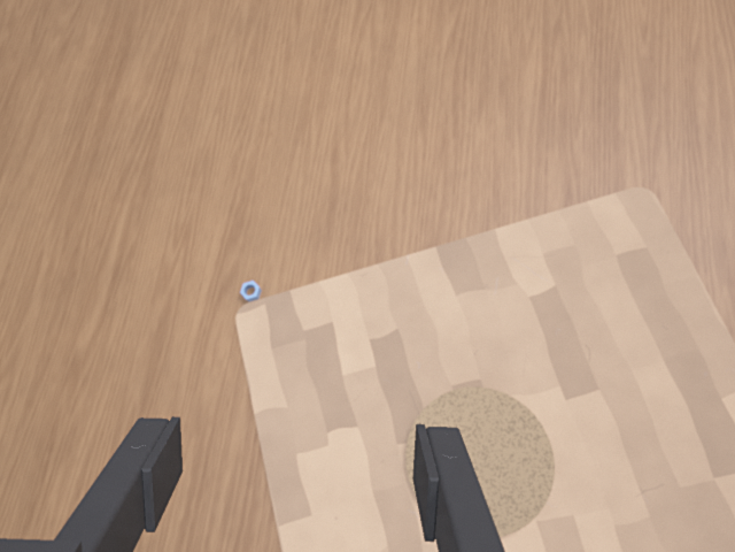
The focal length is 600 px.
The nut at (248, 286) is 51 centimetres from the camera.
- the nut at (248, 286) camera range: 51 centimetres
